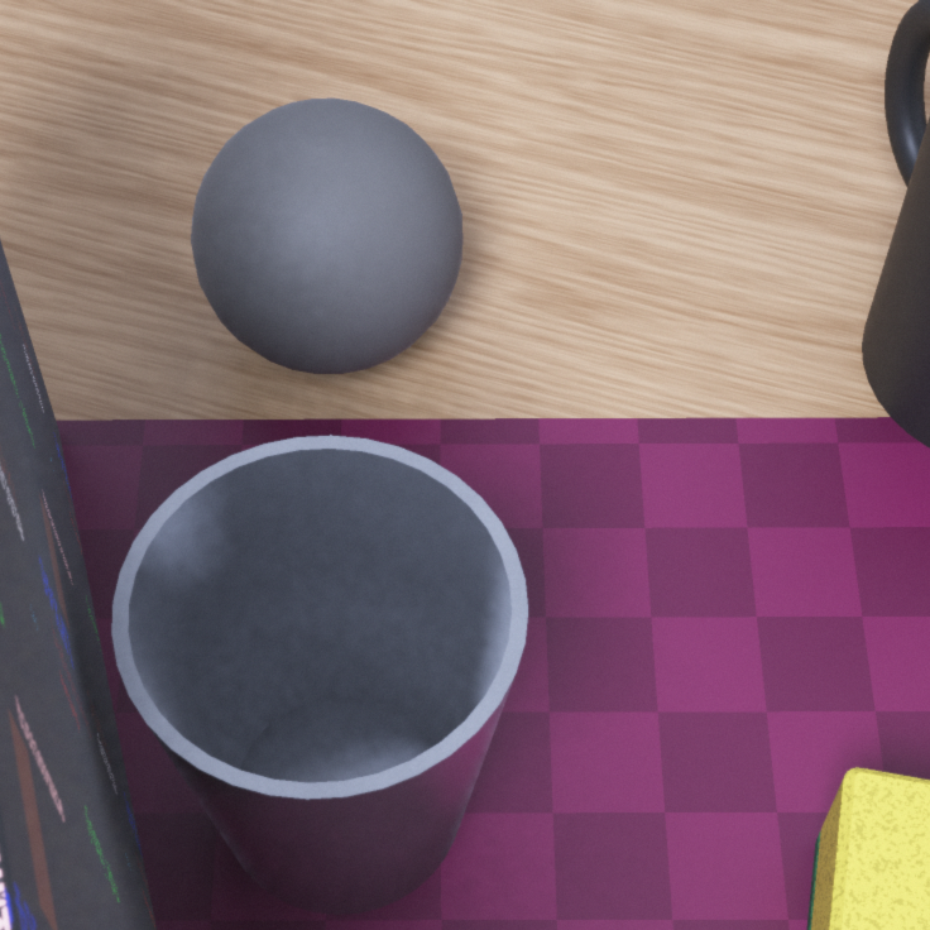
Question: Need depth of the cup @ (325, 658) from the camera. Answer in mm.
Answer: 409 mm

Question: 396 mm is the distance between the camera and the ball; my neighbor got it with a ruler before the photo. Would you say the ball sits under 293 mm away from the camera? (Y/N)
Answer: N

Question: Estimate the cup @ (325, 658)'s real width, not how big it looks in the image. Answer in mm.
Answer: 69 mm

